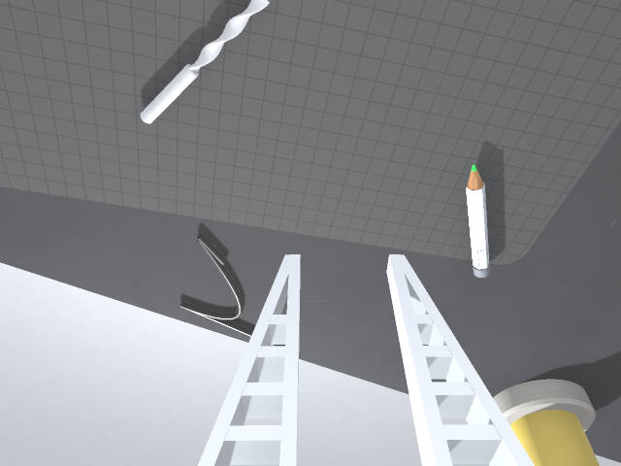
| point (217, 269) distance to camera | 31.8 centimetres |
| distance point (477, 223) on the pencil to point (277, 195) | 12.1 centimetres |
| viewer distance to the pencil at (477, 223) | 27.6 centimetres |
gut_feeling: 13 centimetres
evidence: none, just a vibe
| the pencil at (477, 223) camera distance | 27.6 centimetres |
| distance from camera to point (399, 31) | 21.3 centimetres |
